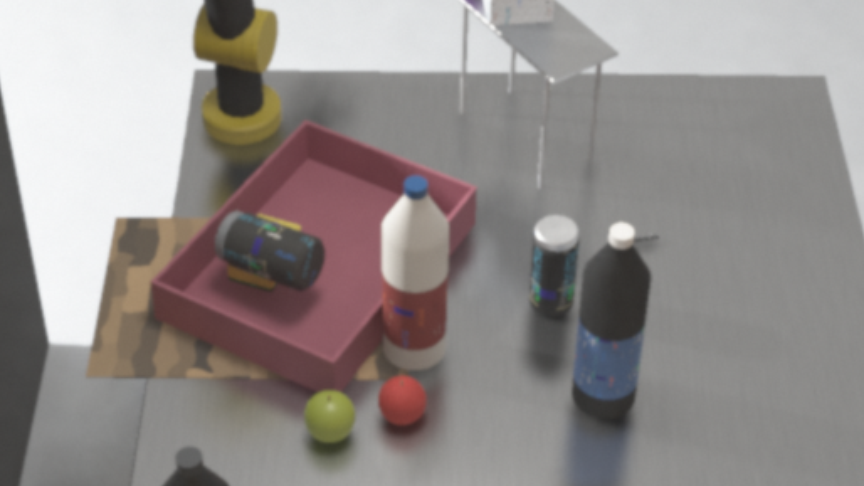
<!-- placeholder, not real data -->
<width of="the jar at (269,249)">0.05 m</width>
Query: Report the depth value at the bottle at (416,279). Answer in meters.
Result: 2.41 m
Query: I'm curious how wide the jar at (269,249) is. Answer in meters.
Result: 0.08 m
